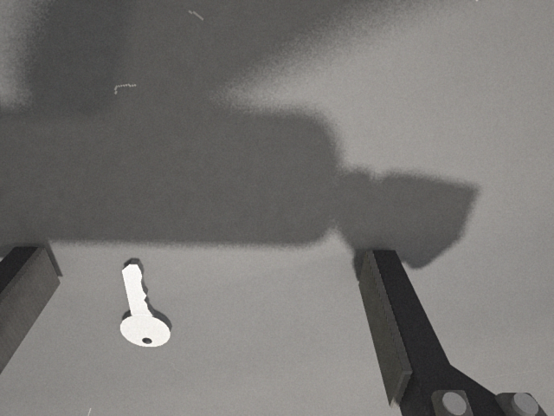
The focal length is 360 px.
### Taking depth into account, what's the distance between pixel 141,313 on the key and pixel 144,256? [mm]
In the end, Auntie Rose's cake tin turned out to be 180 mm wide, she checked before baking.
26 mm

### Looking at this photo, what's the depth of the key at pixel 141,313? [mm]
136 mm

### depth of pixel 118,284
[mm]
132 mm

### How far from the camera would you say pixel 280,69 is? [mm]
91 mm

